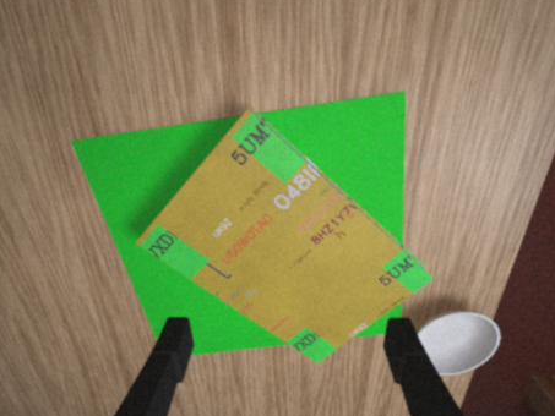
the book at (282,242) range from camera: 28 cm
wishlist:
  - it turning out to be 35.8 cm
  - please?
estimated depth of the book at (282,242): 28 cm
